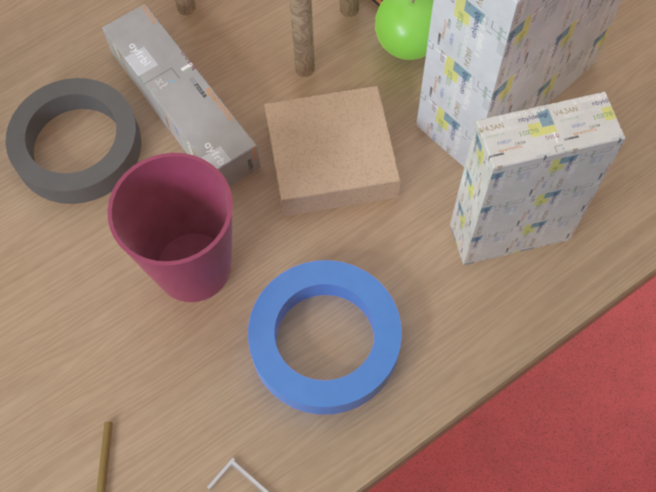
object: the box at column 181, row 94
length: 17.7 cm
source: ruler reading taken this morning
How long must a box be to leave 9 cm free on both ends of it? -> 35.7 cm
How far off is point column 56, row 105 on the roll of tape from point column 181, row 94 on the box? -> 11.3 cm
